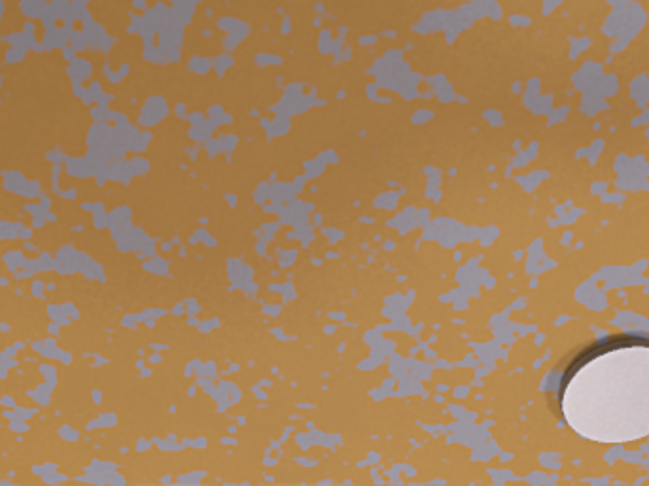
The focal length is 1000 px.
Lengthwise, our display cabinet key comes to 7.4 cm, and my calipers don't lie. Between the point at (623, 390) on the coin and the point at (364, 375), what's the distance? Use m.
0.043 m.
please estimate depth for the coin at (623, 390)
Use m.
0.166 m.
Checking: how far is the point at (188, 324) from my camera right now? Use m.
0.156 m.
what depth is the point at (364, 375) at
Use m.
0.164 m.
